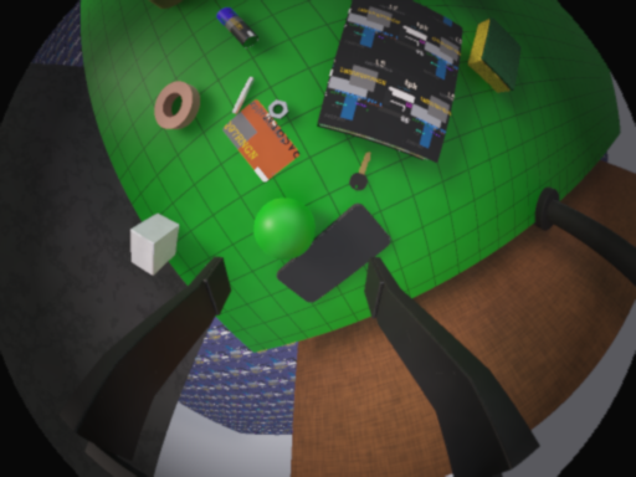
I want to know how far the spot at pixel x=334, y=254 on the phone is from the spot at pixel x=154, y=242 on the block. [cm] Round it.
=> 23 cm
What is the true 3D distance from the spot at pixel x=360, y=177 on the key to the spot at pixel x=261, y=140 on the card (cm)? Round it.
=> 12 cm
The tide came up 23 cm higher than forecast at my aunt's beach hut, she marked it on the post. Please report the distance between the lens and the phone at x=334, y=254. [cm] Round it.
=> 27 cm
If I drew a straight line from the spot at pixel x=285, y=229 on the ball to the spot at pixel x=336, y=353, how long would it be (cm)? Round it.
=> 44 cm
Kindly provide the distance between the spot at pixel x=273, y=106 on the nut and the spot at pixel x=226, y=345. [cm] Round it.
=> 198 cm
